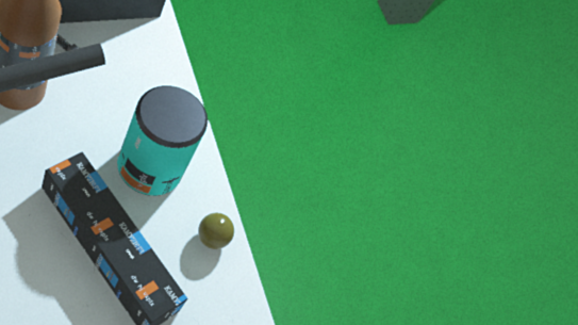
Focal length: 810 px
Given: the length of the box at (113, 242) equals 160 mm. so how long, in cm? It's 16 centimeters long.
